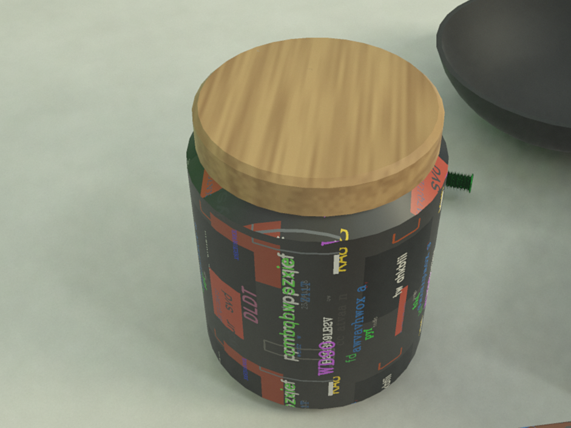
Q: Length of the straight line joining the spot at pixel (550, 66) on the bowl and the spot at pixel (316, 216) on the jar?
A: ~28 cm
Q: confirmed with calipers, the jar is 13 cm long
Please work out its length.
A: 13 cm
